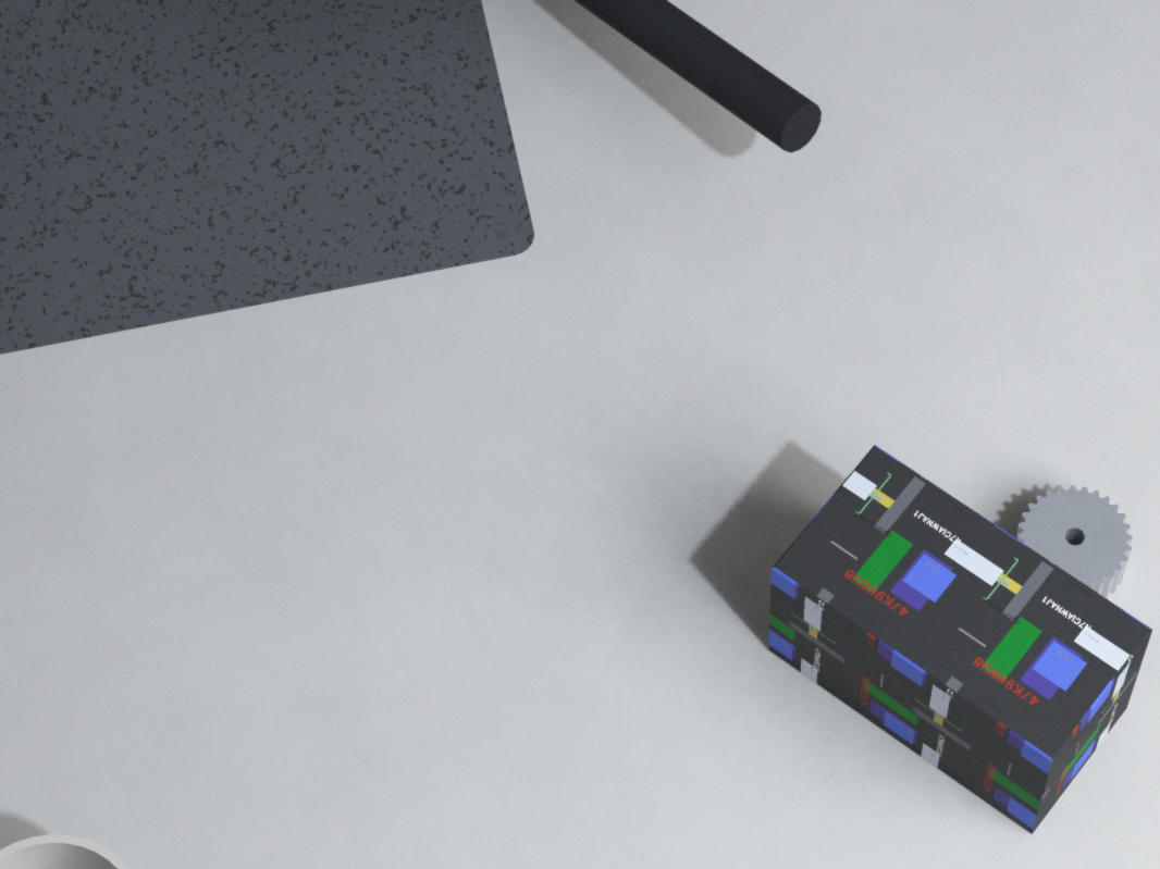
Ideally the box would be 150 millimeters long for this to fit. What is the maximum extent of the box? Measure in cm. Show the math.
Distance from the camera ≈ 103.4 cm
Endpoints: (803, 530), (1102, 739)
Size in the image = √((1102 - 803)² + (739 - 530)²) = 365 px
Focal length ≈ 2870 px
Physical size = distance from the camera × size in the image / focal length = 103.4 × 365 / 2870 = 13.2 cm
